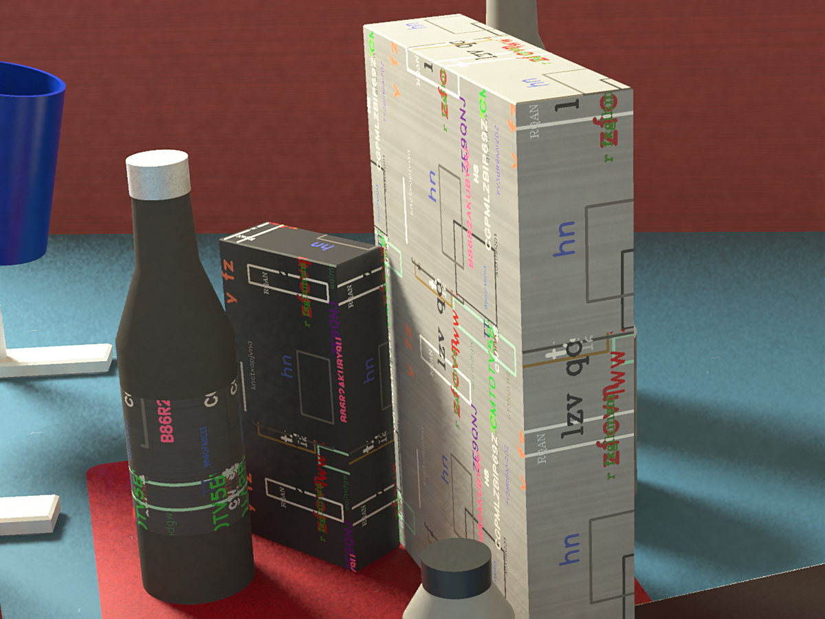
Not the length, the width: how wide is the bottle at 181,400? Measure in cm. That'd be about 5.9 cm.
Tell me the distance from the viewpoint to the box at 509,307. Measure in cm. Estimated at 73.5 cm.
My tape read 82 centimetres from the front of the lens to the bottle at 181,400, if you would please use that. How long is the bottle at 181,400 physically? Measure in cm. It's 22.5 cm long.
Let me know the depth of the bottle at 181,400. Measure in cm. 82 cm from the camera.
